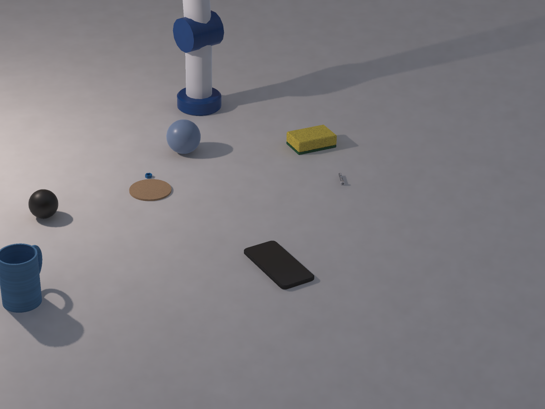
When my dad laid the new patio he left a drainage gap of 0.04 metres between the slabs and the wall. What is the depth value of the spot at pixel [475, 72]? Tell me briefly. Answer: Depth: 2.74 metres.
